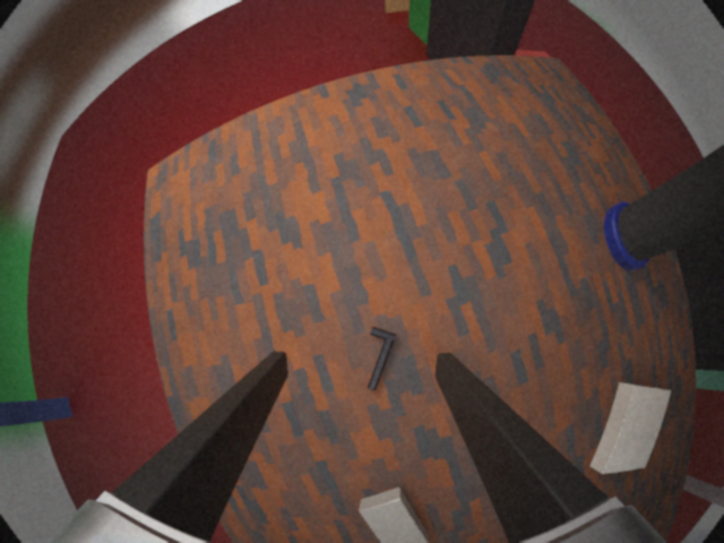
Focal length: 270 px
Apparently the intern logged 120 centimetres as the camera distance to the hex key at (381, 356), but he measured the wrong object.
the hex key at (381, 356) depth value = 23.5 centimetres.
